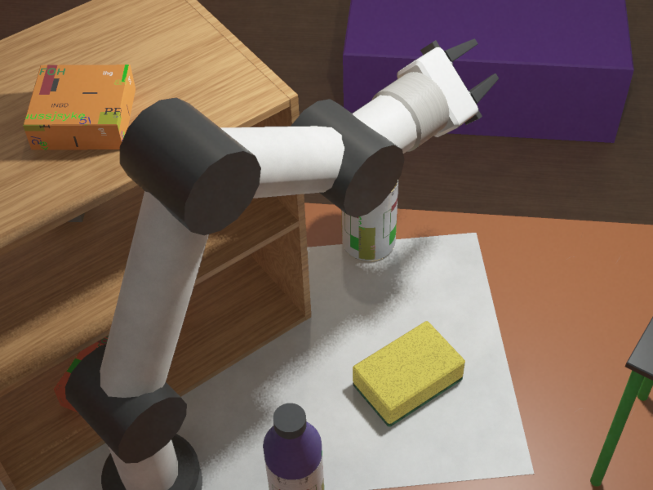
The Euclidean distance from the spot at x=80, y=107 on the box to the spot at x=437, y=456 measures 51 cm.
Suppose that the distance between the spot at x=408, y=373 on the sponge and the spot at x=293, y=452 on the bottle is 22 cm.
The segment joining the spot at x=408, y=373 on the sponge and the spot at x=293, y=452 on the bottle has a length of 22 cm.
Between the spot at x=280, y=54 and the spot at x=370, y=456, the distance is 187 cm.
